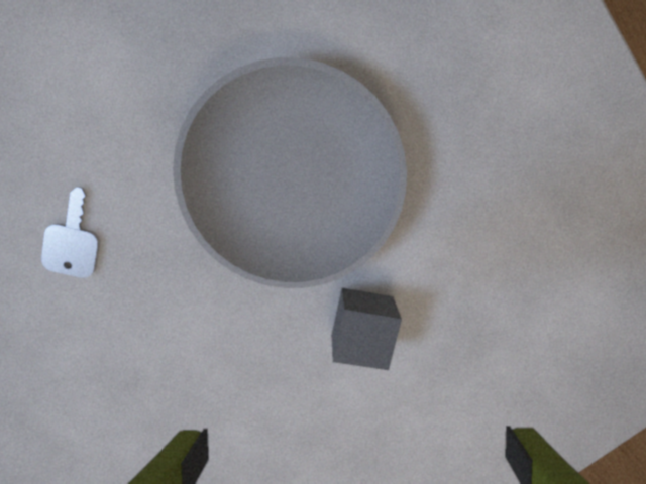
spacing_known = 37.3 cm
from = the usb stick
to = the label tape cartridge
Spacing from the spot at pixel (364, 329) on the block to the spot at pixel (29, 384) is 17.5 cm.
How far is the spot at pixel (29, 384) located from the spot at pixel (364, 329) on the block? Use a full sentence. The spot at pixel (364, 329) on the block and the spot at pixel (29, 384) are 17.5 cm apart.
